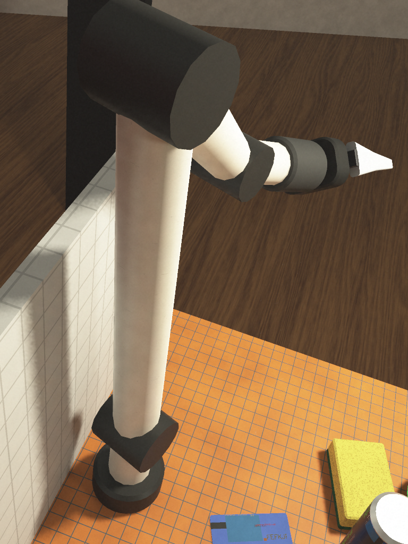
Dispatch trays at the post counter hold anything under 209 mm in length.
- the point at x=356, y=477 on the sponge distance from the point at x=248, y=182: 359 mm.
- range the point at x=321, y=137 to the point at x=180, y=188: 355 mm.
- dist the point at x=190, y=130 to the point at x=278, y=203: 2049 mm.
